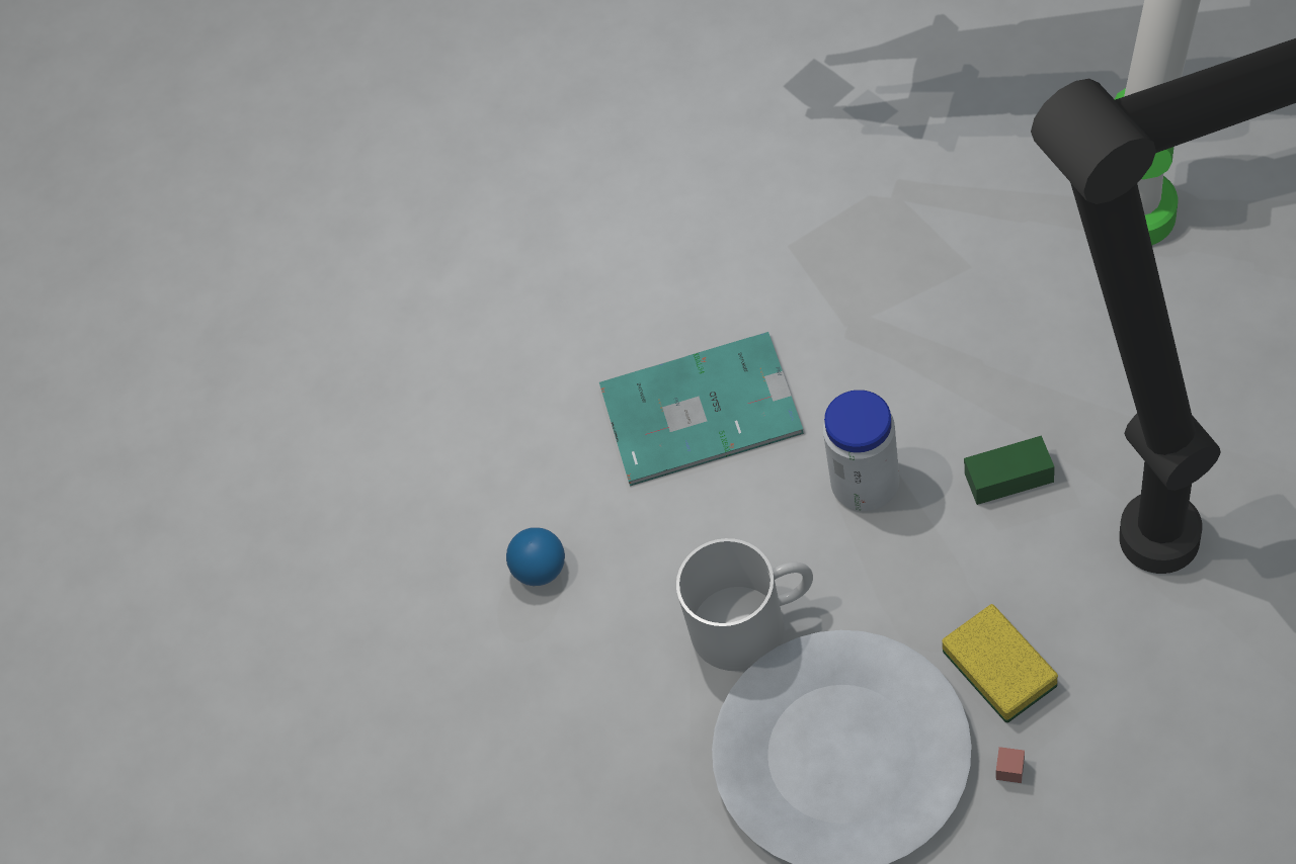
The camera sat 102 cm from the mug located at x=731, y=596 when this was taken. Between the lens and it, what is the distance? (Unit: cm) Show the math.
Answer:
Distance ~ 102.0 cm, as given
So the depth is 102.0 cm.
